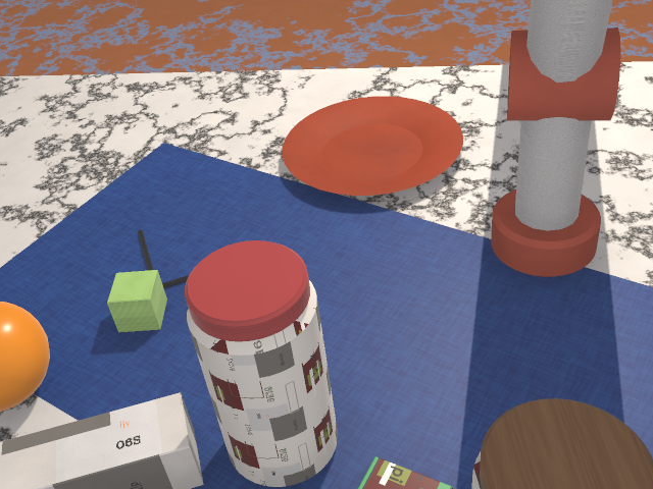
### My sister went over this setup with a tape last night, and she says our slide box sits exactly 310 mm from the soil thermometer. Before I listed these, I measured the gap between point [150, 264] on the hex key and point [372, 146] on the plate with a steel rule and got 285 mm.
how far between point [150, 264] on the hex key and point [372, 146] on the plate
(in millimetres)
285 mm.

